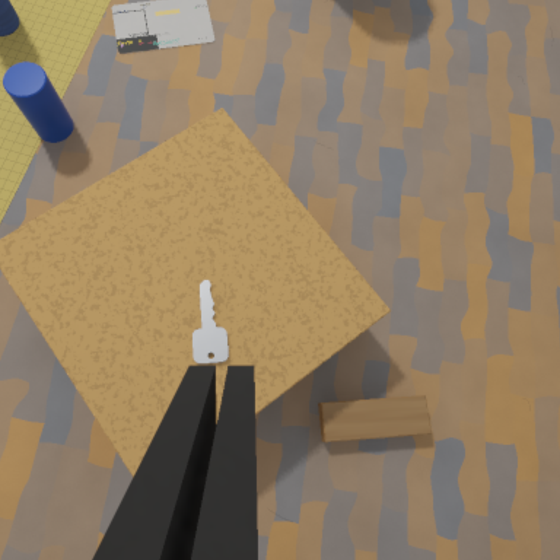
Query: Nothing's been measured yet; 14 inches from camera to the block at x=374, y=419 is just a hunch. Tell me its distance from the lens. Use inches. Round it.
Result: 11 inches
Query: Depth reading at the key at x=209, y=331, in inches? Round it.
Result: 10 inches
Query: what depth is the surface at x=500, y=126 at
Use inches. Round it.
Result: 15 inches
